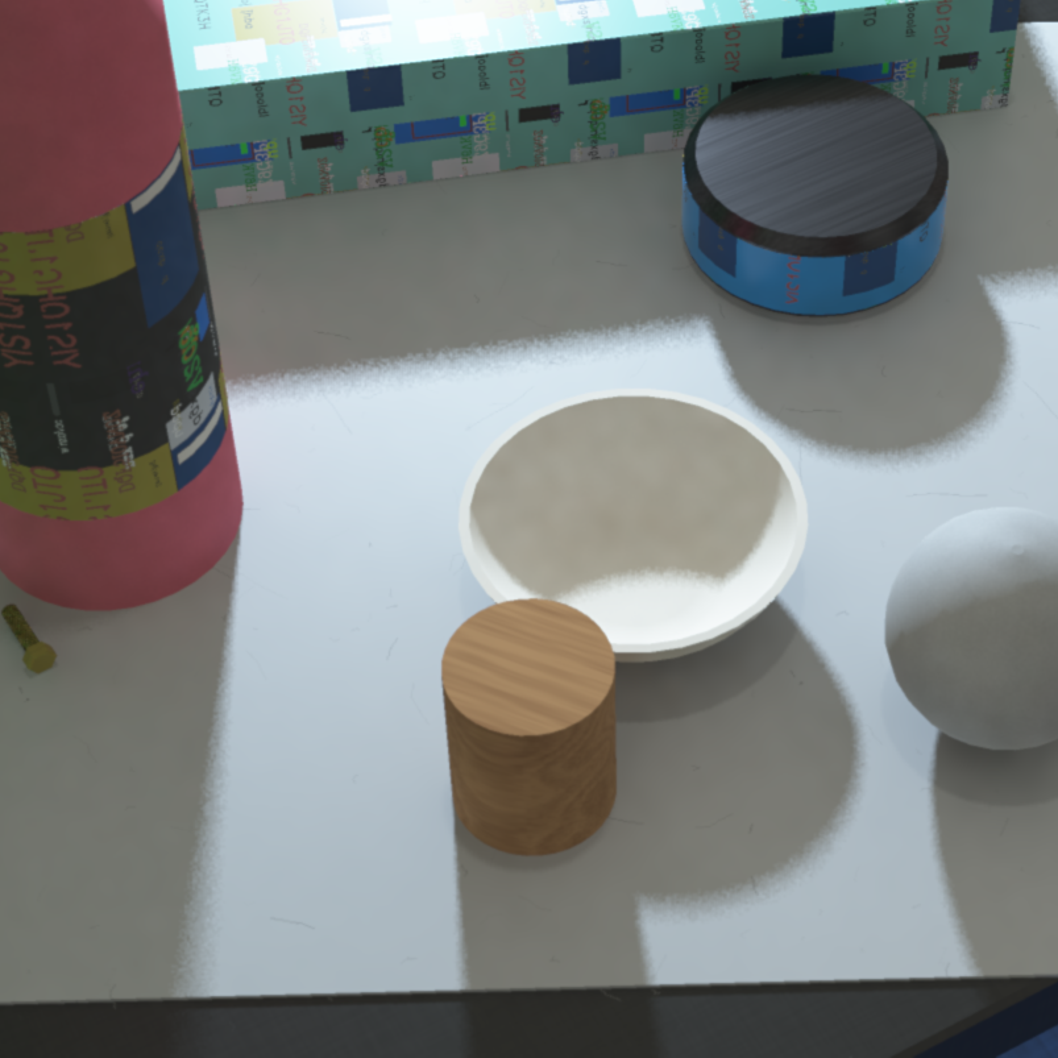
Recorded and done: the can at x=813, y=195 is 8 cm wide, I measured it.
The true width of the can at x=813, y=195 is 8 cm.
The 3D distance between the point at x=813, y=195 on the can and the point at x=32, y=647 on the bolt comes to 27 cm.
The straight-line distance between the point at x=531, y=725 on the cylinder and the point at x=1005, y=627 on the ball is 12 cm.
